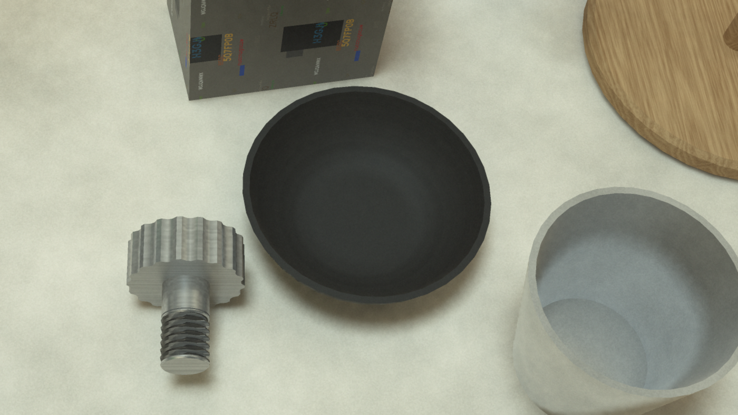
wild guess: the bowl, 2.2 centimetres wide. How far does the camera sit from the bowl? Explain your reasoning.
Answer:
Physical size ~ 10.9 cm
Endpoints: (242, 189), (490, 201)
Size in pixels = sqrt((490 - 242)**2 + (201 - 189)**2) = 248 px
Focal length ~ 1160 px
Depth = focal length * physical size / size in pixels = 1160 * 10.9 / 248 = 51.0 cm
